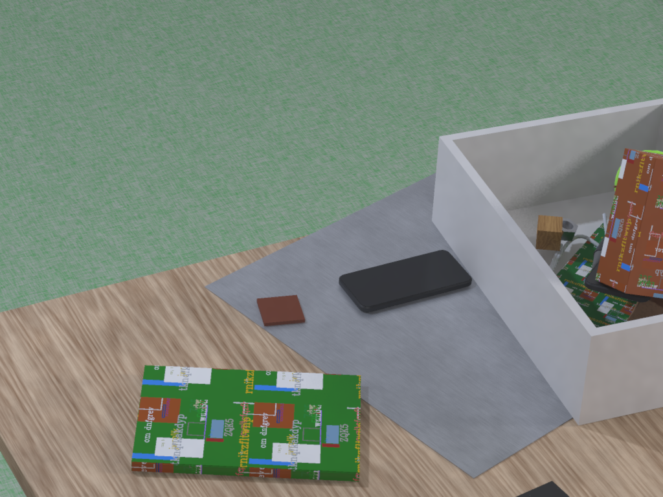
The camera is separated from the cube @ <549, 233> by 2.6 m.
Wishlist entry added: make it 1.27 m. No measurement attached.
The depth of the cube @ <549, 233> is 2.6 m.
